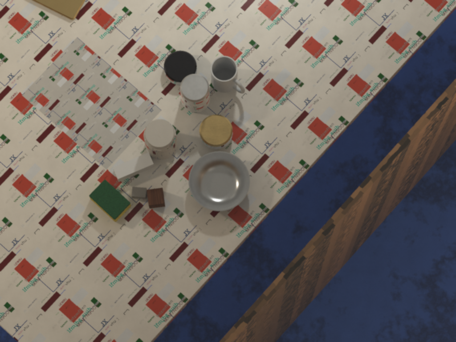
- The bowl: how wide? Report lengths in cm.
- 15 cm
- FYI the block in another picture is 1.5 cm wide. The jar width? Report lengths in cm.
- 8 cm
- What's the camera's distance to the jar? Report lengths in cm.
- 407 cm
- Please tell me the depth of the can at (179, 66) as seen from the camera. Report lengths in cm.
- 420 cm
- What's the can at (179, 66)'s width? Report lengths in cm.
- 9 cm
